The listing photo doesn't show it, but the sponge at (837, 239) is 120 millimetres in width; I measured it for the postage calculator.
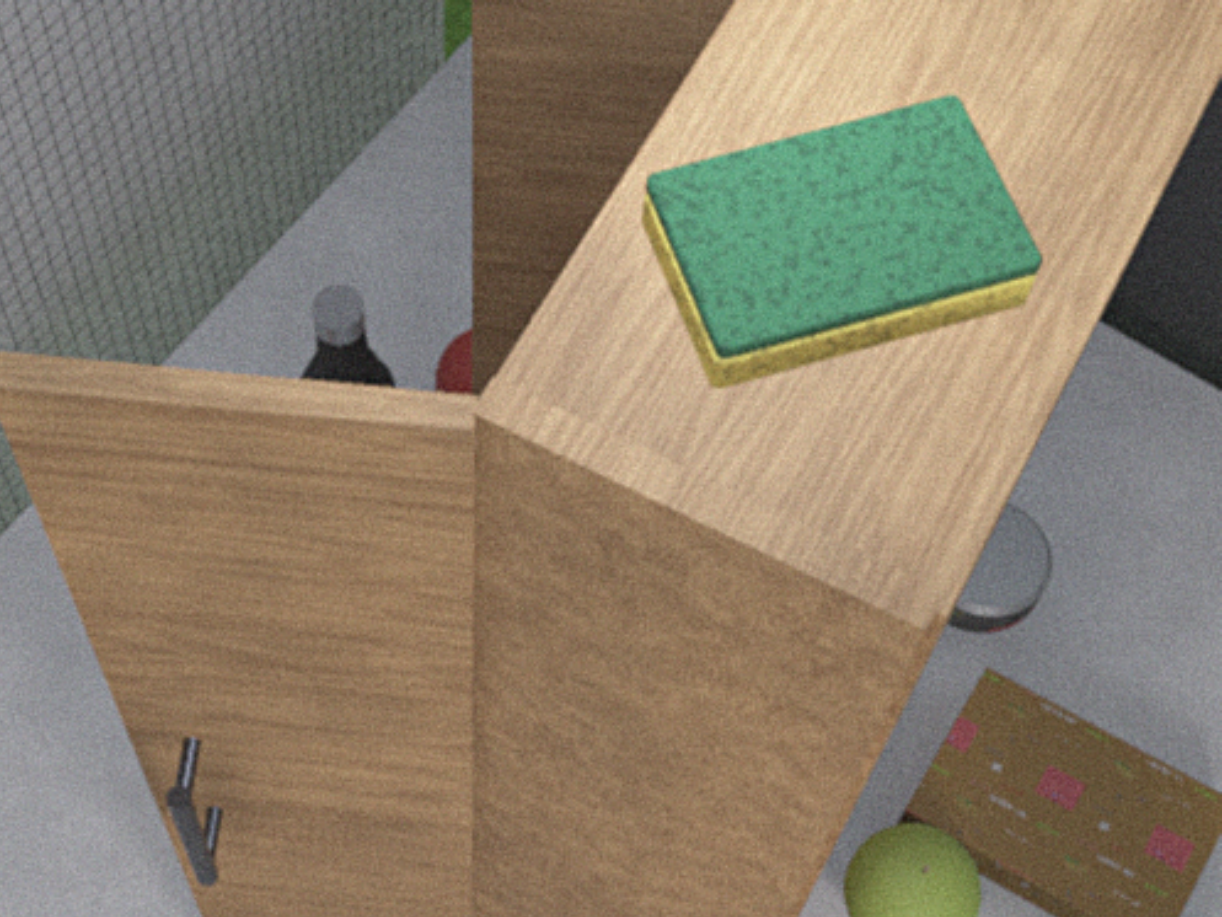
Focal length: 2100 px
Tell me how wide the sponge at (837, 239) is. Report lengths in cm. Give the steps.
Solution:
Real size ≈ 12.0 cm (given)
No estimate is needed, so the answer is 12.0 cm.
